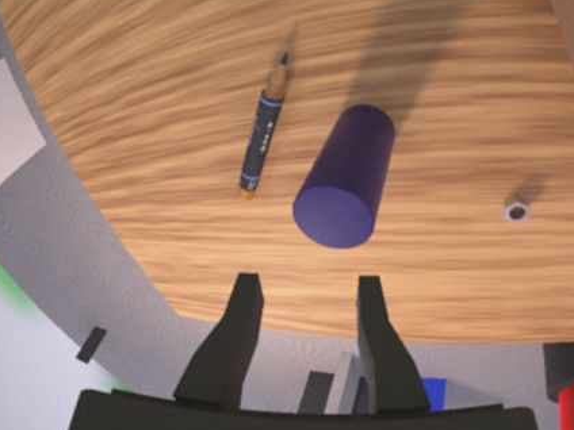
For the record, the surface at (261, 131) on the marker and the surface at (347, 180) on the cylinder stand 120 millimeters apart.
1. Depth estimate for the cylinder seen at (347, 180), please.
Roughly 187 millimeters
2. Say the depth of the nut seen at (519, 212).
Roughly 260 millimeters
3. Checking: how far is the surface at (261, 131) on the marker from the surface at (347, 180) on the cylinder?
120 millimeters
